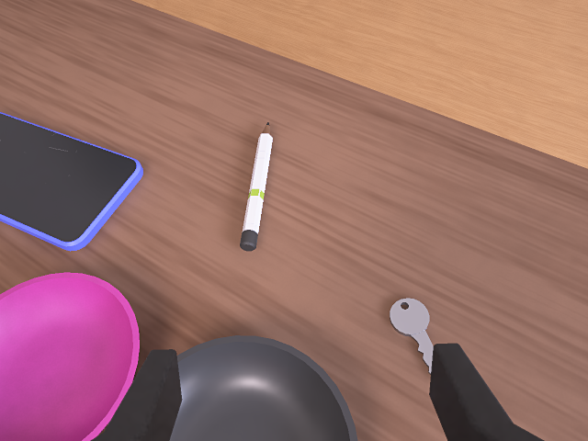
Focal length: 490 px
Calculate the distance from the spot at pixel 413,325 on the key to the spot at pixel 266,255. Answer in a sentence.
It comes to 8.6 cm.
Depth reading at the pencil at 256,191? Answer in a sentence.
Its depth is about 28.5 cm.
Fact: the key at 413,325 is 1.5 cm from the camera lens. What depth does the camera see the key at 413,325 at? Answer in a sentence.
1.5 cm can't be right. It looks like about 23.7 cm.
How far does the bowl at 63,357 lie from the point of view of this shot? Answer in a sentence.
The depth is 24.1 cm.
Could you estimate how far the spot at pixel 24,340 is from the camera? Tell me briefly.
24.7 cm or so.
